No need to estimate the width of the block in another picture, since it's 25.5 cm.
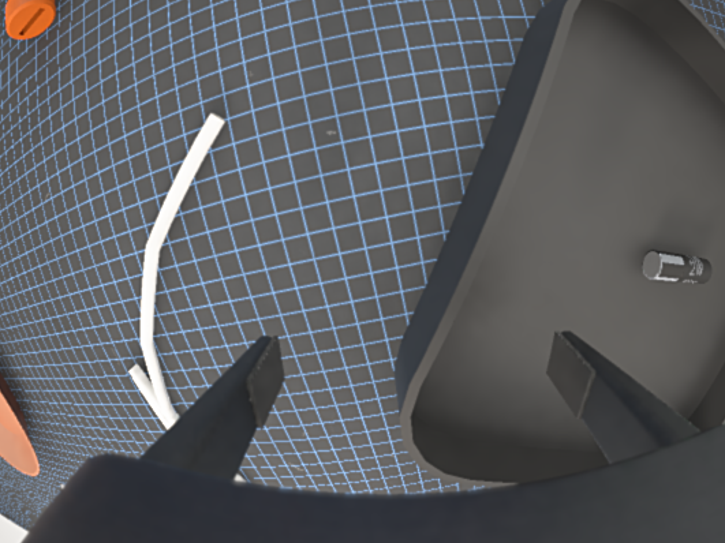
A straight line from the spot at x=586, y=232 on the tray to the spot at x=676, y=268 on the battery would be 5.6 cm long.
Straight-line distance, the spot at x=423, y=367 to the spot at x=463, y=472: 7.1 cm.
